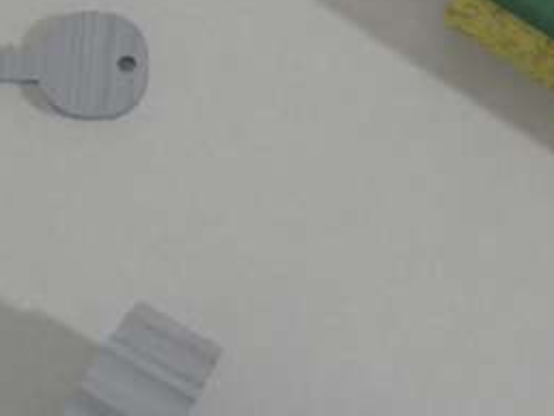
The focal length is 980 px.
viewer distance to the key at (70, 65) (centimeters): 21.4
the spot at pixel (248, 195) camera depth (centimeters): 21.6
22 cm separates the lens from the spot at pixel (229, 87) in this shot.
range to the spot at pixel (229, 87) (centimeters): 22
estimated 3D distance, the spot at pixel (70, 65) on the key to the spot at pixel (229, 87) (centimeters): 3.6
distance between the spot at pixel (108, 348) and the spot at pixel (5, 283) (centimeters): 5.4
